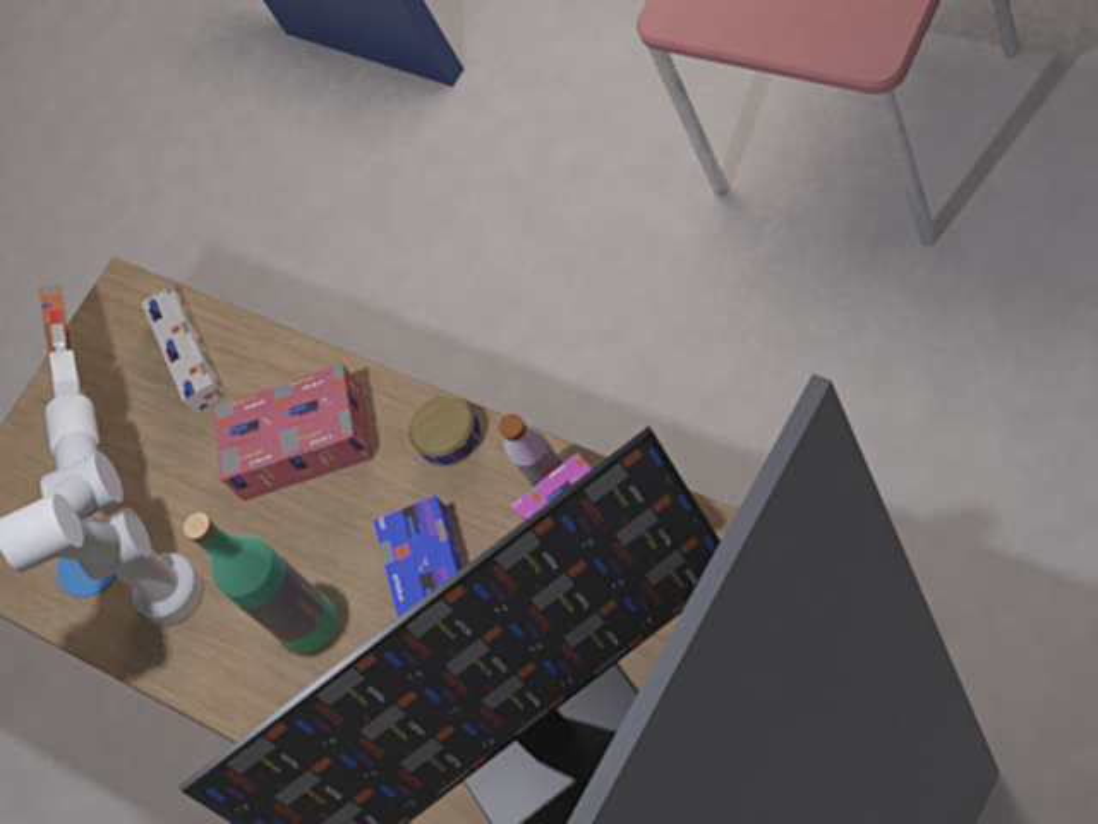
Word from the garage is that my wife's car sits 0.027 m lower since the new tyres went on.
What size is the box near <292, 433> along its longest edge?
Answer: 0.19 m.
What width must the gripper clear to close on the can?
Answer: 0.08 m.
